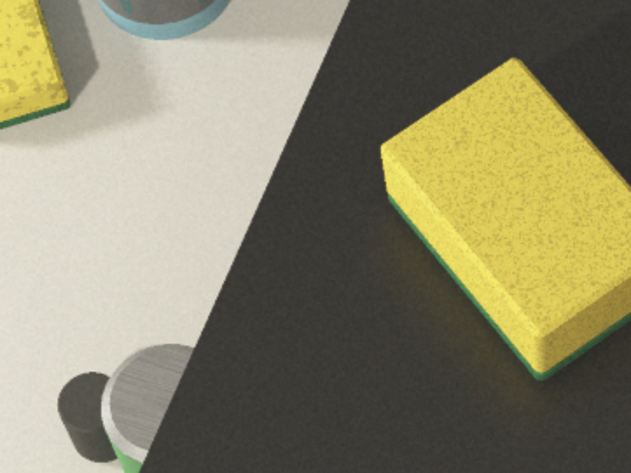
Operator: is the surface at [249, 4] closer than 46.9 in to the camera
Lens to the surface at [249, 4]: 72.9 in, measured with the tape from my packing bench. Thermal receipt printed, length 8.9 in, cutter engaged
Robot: no
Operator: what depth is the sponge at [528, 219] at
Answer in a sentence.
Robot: The camera is 49.9 in from the sponge at [528, 219].
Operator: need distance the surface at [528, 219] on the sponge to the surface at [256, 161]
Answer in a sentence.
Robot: It comes to 21.7 in.
